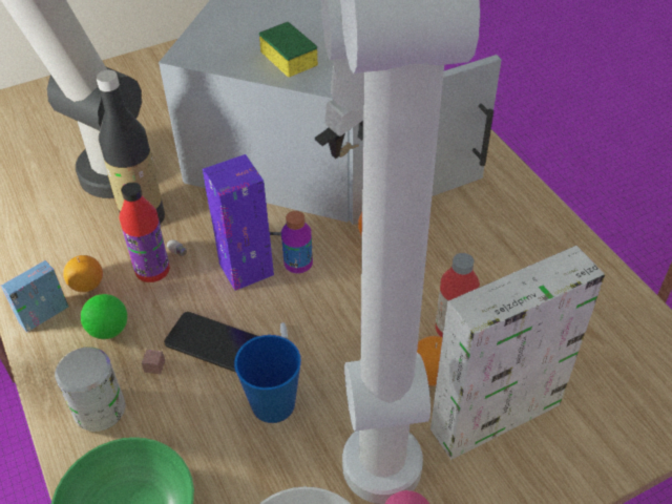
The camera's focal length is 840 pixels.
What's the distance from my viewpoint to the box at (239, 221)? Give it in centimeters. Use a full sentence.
The box at (239, 221) is at a depth of 125.9 cm.
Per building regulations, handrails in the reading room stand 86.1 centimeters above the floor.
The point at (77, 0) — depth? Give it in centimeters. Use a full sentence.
The point at (77, 0) is at a depth of 168.3 cm.
